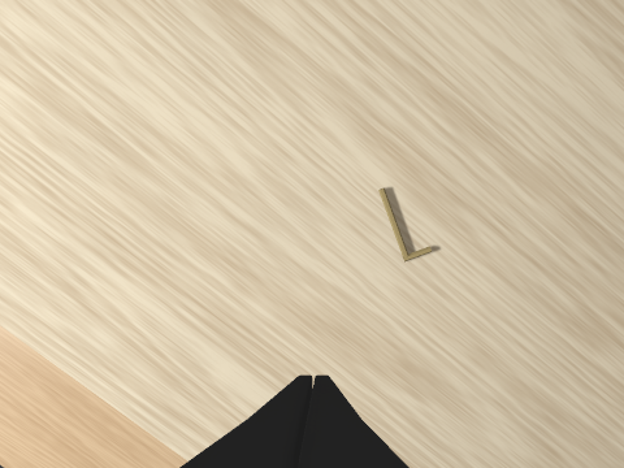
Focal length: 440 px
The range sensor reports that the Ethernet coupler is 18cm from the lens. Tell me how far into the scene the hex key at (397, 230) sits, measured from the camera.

25.2cm.

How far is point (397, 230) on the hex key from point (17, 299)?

23.1cm.

